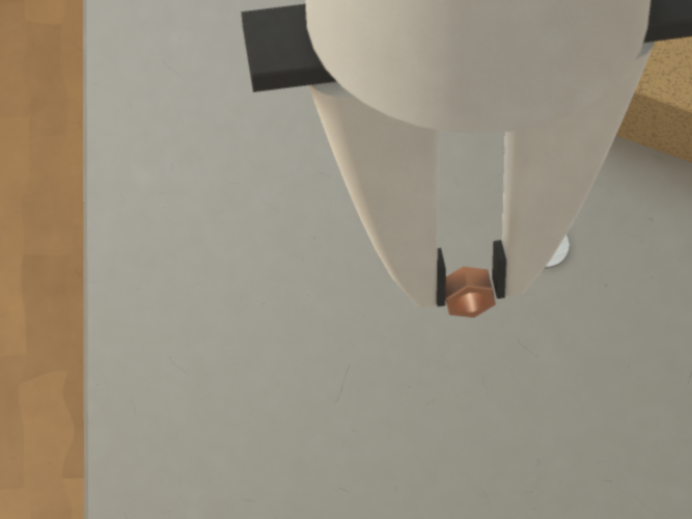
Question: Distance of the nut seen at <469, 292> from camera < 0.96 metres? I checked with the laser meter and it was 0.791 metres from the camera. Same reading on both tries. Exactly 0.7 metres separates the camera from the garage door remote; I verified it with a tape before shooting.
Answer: Yes

